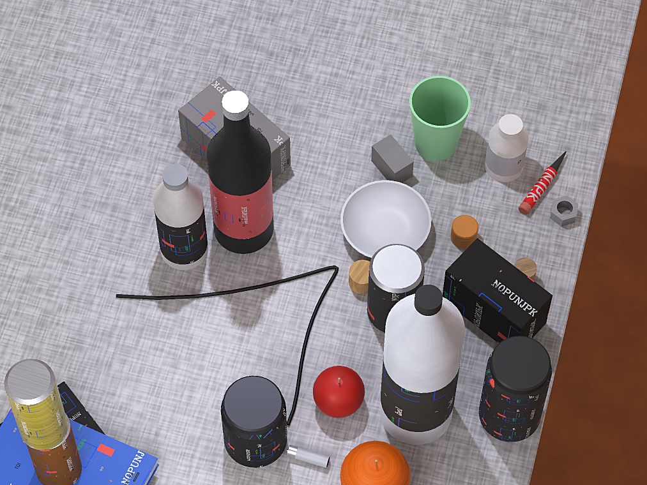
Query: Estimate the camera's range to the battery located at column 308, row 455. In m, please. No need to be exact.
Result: 2.4 meters
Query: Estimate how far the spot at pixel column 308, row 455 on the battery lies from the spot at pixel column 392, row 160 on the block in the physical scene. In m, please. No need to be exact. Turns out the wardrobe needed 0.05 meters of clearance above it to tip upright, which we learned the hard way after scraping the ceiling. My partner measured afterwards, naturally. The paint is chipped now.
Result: 0.4 meters
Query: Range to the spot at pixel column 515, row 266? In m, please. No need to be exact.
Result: 2.5 meters
